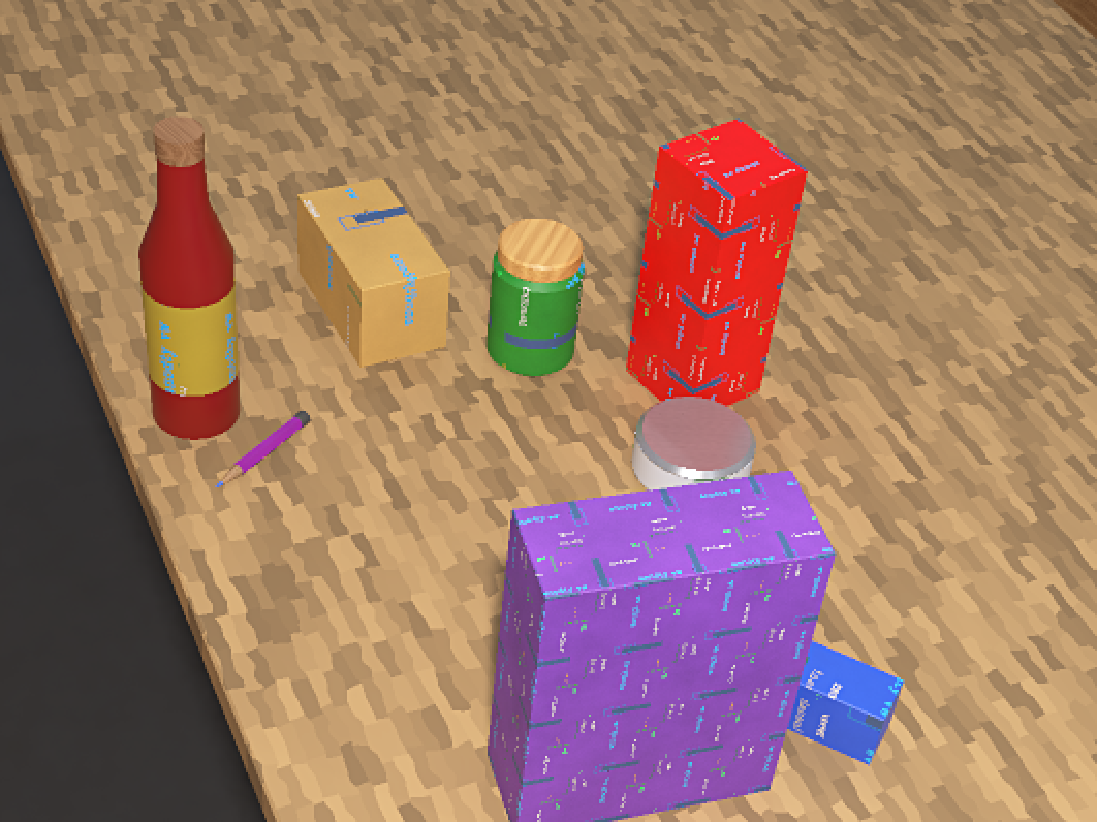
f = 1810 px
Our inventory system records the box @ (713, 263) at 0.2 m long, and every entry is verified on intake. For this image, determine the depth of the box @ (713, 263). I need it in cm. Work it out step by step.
True span ≈ 20.0 cm (as stated)
Edge pixels: (694, 394), (739, 119)
Span in the image = √((739 − 694)² + (394 − 119)²) = 279 px
Distance = focal length × true span / span in the image = 1810 × 20.0 / 279 = 129.7 cm
